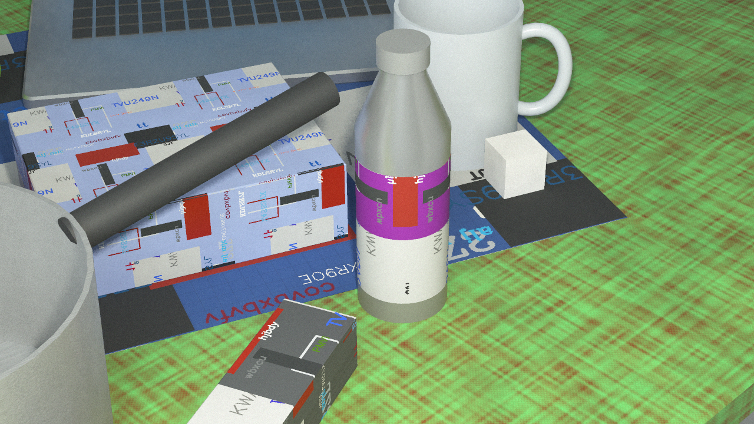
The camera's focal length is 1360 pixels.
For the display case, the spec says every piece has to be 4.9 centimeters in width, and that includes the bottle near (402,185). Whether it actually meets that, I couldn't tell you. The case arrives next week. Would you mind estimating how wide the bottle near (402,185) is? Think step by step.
Depth ~ 78.1 cm
Edges: (355, 175), (450, 175)
Size in the image = 450 - 355 = 95 px
Actual size = depth * size in the image / focal length = 78.1 * 95 / 1360 = 5.5 cm
